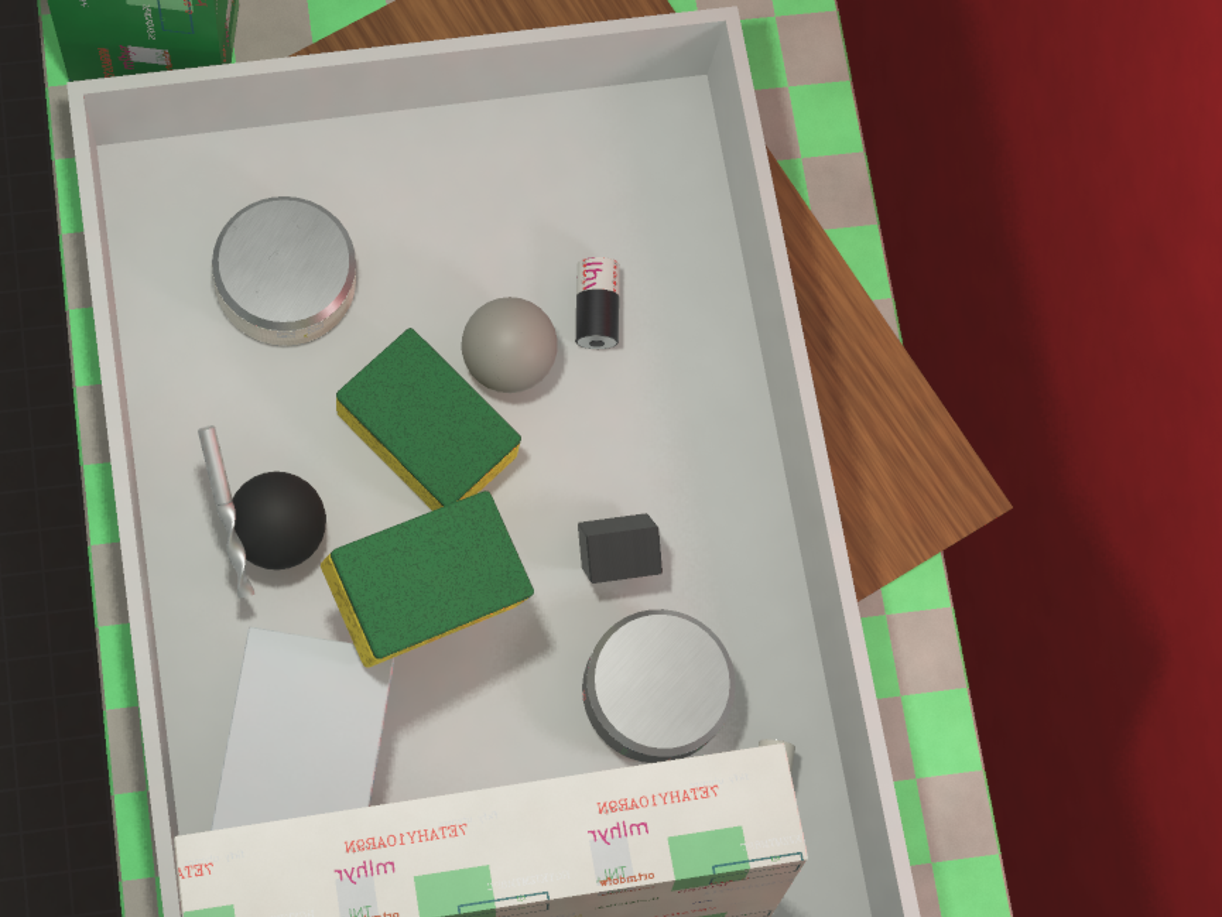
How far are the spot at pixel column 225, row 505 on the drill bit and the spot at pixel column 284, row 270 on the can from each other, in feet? 0.5
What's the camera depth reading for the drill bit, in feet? 4.1
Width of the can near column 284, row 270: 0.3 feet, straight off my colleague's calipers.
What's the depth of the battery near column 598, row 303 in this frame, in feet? 4.7
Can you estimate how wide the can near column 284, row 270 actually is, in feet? 0.3
